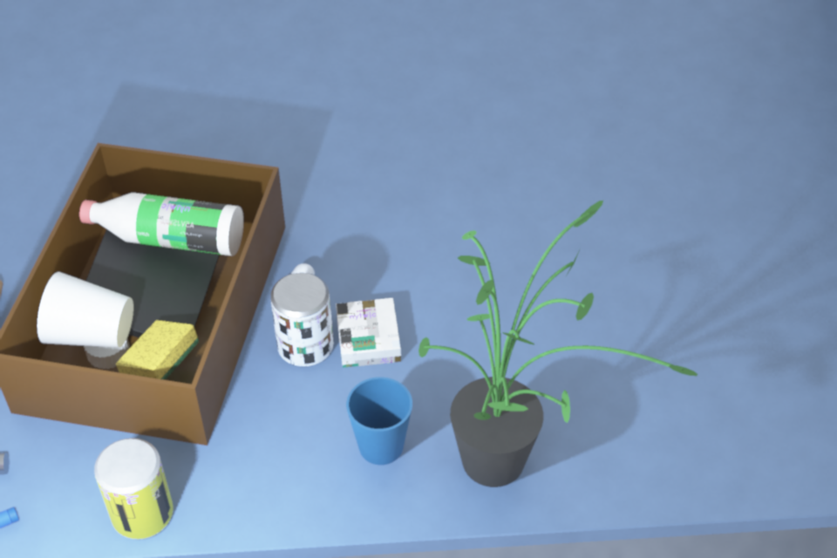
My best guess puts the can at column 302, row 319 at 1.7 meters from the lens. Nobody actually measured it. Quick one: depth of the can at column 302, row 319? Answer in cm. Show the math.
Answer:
Real size ≈ 7.1 cm
Edges: (274, 322), (330, 317)
Apparent size = √((330 − 274)² + (322 − 317)²) = 56 px
Focal length ≈ 1290 px
Distance from the camera = focal length × real size ÷ apparent size = 1290 × 7.1 ÷ 56 = 163.6 cm
